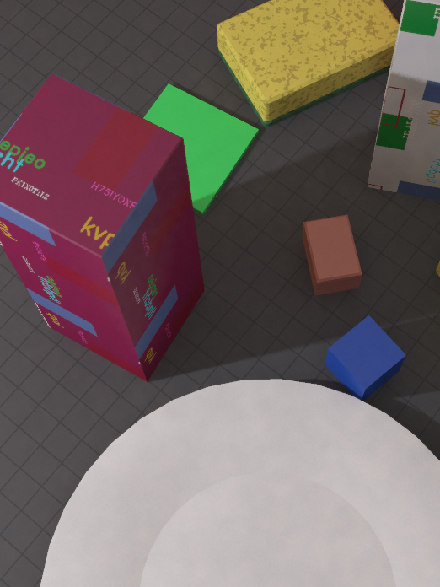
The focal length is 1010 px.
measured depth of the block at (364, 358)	596 mm
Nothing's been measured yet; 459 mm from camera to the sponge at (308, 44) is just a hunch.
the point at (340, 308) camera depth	643 mm
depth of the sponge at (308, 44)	677 mm
